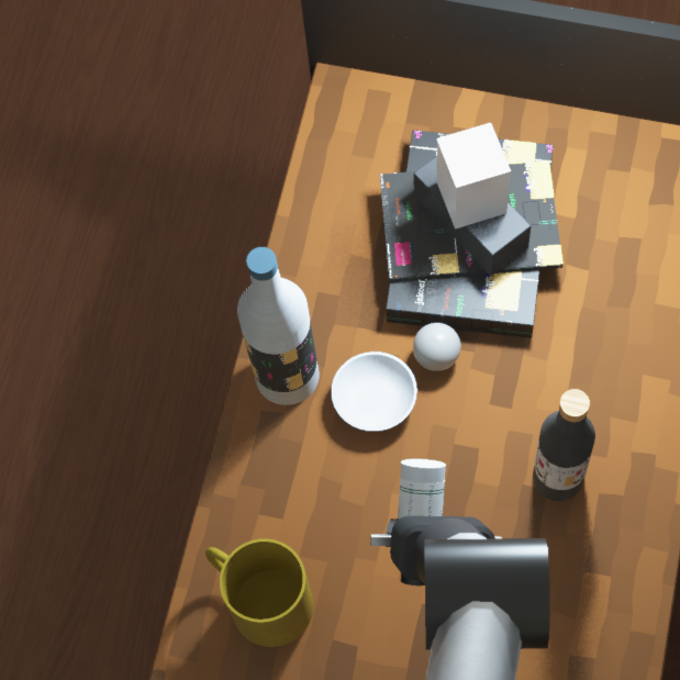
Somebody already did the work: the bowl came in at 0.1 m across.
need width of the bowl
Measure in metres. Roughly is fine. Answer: 0.1 m.
